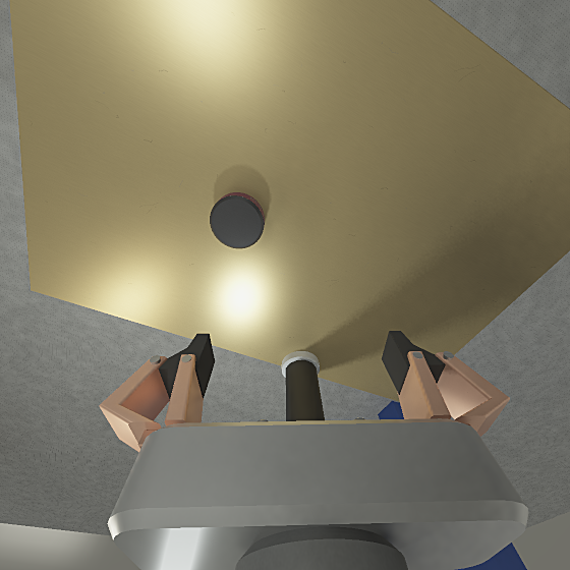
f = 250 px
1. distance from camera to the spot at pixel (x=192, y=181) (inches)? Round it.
15
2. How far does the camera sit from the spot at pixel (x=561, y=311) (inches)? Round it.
53
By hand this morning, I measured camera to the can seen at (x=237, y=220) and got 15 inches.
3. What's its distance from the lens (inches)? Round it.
15
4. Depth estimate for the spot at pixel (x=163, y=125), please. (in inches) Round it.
14
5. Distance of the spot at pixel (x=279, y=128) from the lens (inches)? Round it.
14
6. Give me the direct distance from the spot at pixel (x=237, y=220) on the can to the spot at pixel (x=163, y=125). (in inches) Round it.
6
